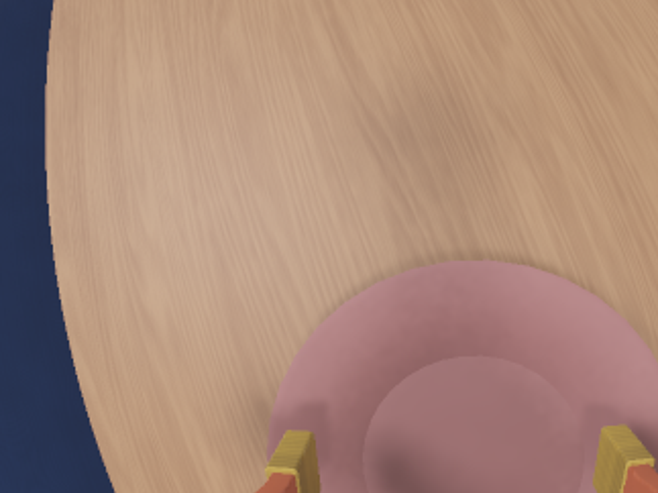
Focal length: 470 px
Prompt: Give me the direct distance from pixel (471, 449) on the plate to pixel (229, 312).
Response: 109 millimetres.

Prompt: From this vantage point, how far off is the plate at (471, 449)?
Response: 150 millimetres.

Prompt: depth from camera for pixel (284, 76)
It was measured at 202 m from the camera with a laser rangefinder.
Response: 202 m can't be right. It looks like about 202 millimetres.

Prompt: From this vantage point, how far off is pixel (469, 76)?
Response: 175 millimetres.

